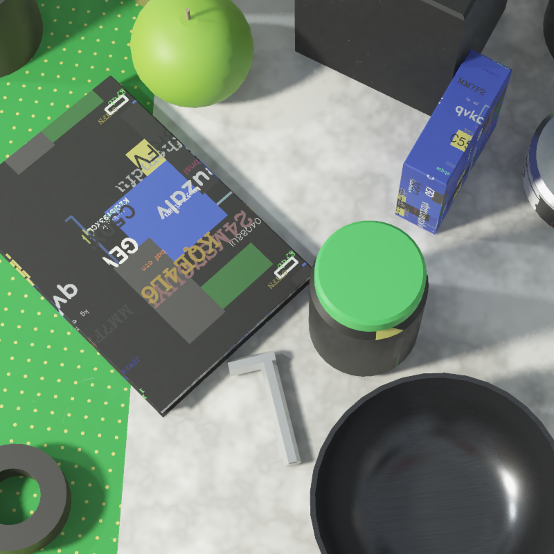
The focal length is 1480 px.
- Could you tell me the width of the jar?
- In reality, the jar is 65 millimetres wide.
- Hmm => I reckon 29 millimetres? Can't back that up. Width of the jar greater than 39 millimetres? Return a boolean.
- true
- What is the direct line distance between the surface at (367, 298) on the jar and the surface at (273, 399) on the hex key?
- The distance from the surface at (367, 298) on the jar to the surface at (273, 399) on the hex key is 108 millimetres.
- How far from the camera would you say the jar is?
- The jar sits 801 millimetres from the camera.
